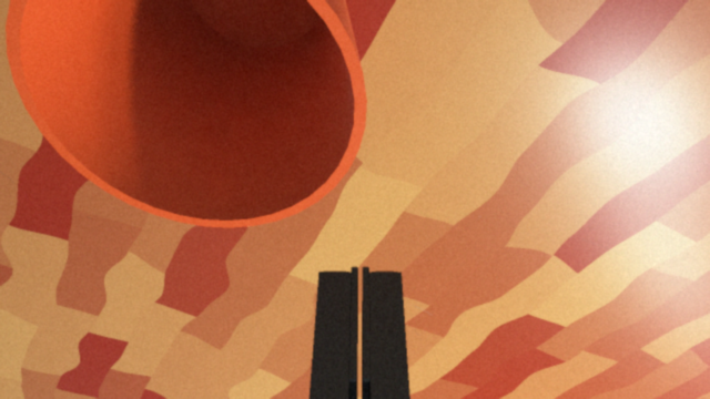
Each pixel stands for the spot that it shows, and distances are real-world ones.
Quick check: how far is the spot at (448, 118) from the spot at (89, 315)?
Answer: 26.9 centimeters
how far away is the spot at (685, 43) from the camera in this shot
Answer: 20.8 centimeters
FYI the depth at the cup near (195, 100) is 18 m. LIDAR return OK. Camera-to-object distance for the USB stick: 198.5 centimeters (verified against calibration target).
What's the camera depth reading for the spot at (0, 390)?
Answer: 42.4 centimeters
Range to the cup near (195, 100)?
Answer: It looks closer to 18.4 centimeters, so I'd double-check that 18 m.
